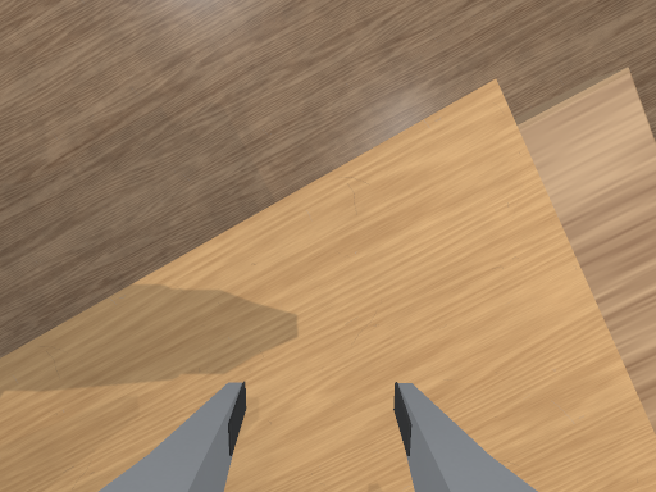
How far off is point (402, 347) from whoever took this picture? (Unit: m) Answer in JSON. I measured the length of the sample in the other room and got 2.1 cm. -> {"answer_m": 0.17}
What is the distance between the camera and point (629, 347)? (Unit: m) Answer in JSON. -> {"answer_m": 0.174}
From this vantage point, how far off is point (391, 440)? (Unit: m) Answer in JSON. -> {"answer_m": 0.179}
